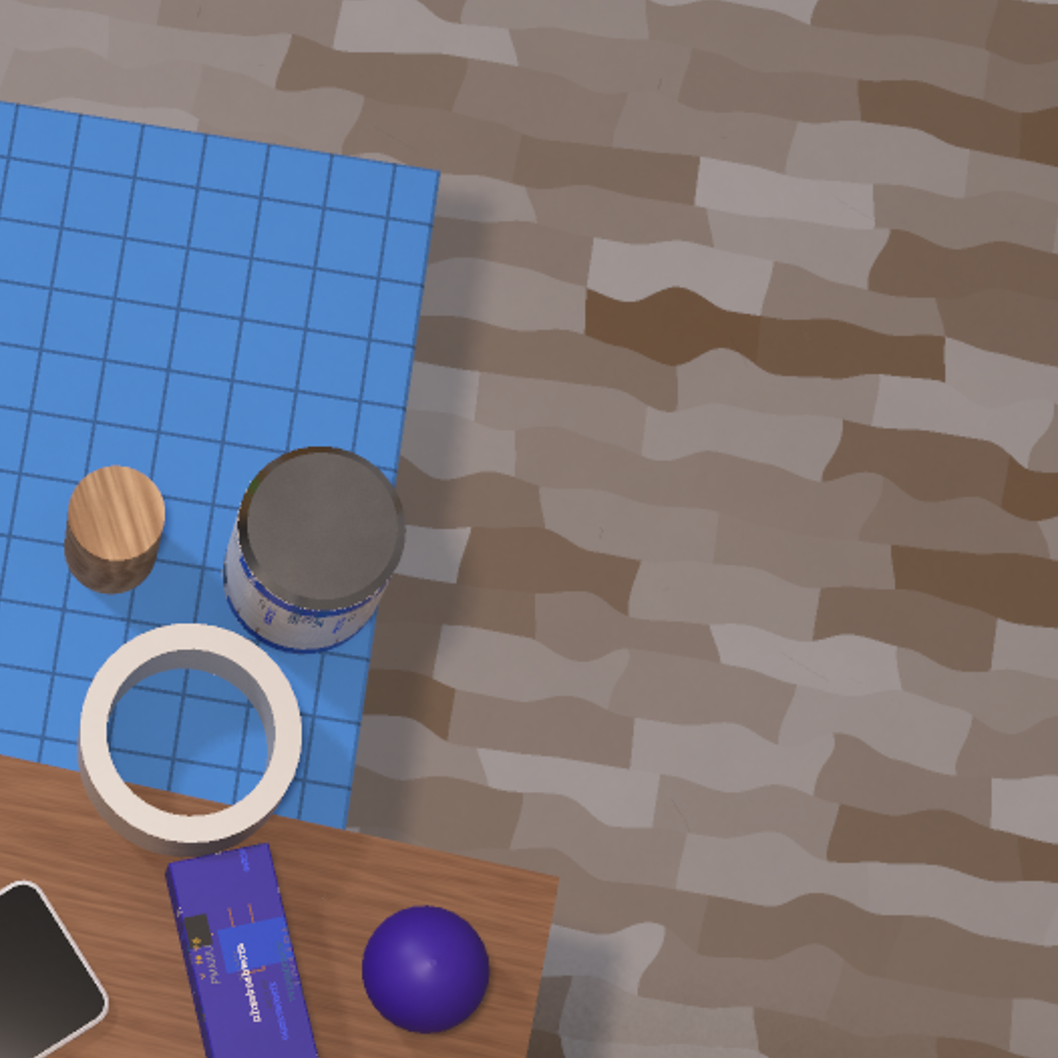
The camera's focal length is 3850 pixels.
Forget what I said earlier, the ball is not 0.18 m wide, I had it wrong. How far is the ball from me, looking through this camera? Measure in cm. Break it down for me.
True size ≈ 5.5 cm
Opposite edges: (363, 969), (487, 969)
Apparent size = 487 - 363 = 124 px
Distance from the camera = focal length × true size / apparent size = 3850 × 5.5 / 124 = 170.8 cm
